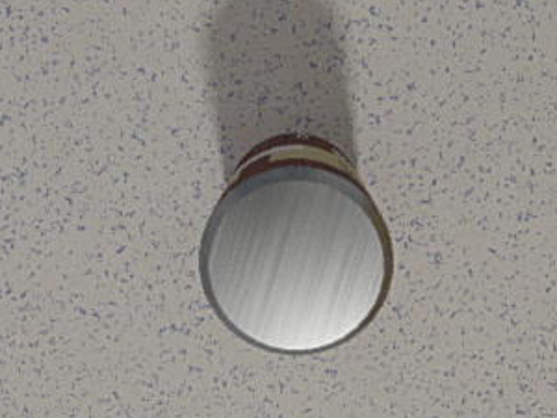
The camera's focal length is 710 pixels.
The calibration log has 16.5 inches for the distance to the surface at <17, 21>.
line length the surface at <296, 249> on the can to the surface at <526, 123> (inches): 8.2
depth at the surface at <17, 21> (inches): 16.5
